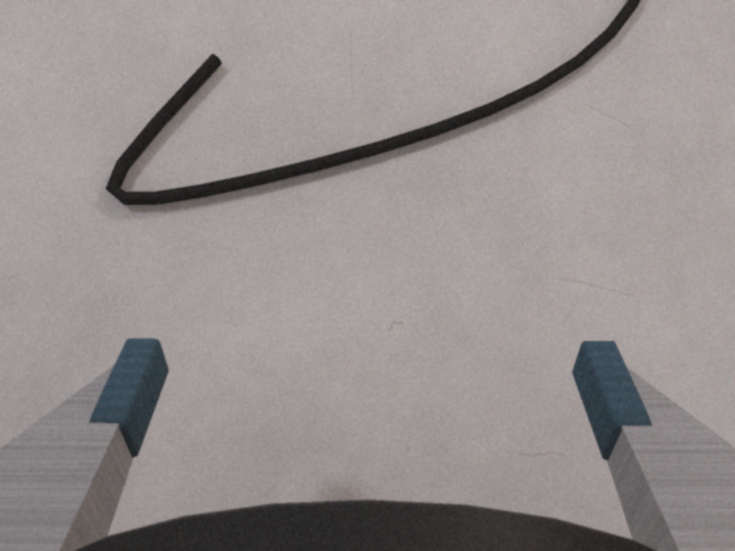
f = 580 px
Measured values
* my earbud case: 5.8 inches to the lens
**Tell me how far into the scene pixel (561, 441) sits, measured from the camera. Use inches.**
Maybe 6.3 inches.

